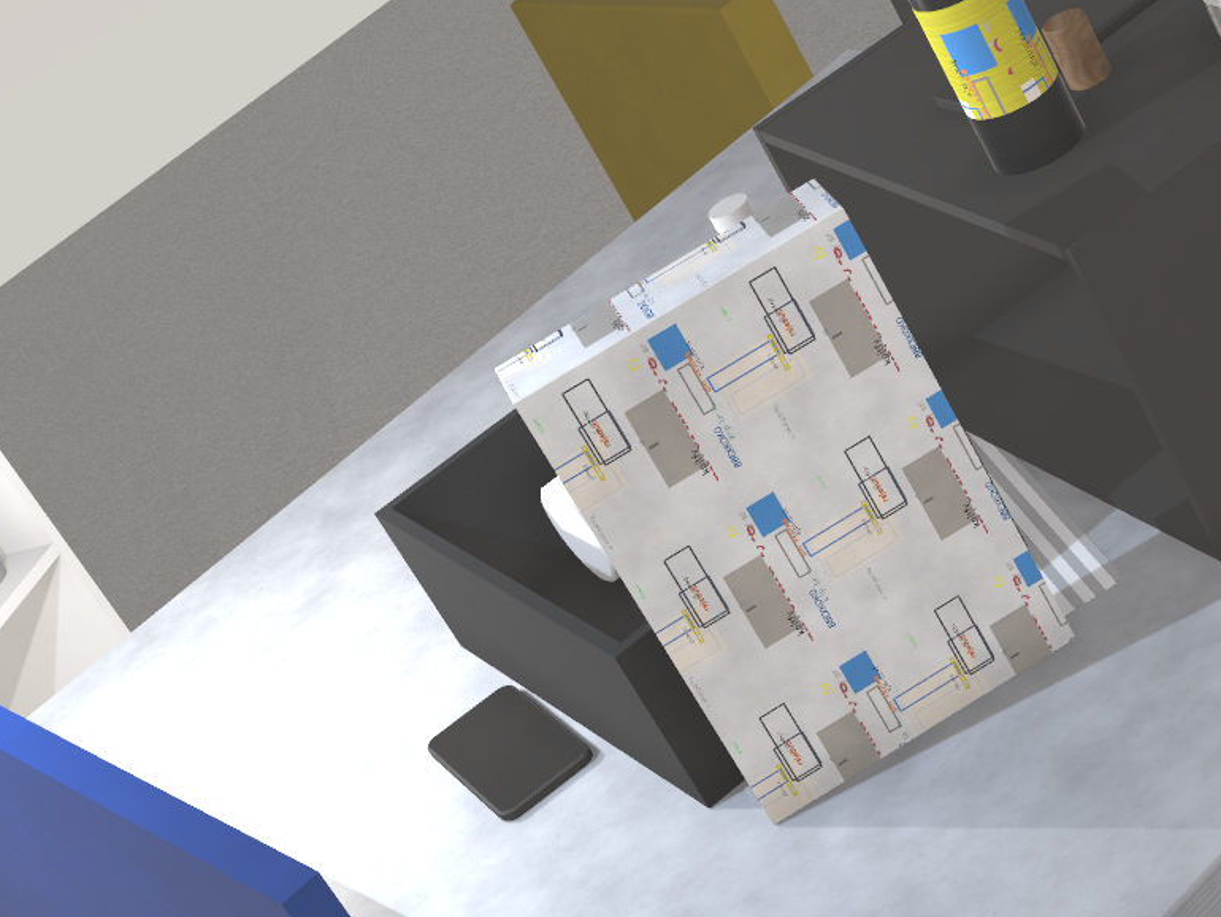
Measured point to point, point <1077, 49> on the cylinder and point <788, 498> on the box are 34cm apart.
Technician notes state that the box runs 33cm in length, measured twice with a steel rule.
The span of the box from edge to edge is 21cm.
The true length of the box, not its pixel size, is 33cm.
